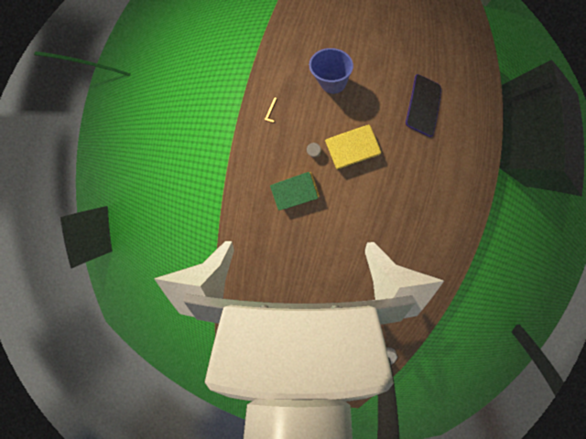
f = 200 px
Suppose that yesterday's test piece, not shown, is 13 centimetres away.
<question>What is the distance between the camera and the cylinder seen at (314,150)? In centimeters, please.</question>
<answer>37.5</answer>
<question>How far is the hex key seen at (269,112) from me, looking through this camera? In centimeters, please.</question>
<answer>39.7</answer>
